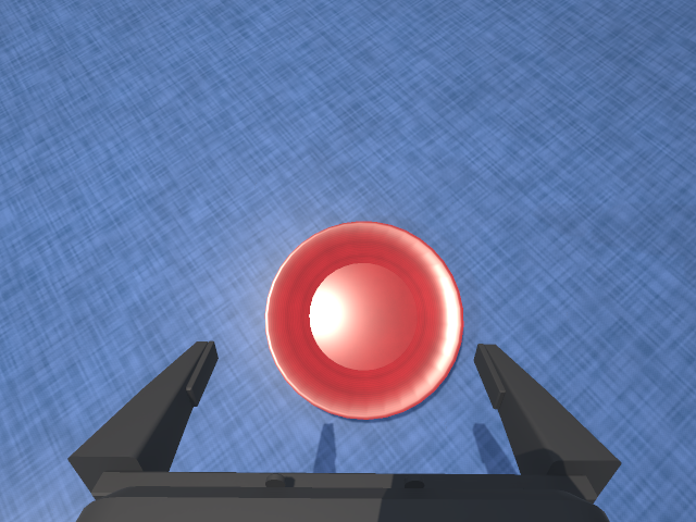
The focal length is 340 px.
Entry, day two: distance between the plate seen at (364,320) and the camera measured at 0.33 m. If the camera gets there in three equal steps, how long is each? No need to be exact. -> 0.11 m.
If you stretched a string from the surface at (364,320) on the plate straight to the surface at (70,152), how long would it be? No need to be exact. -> About 0.41 m.
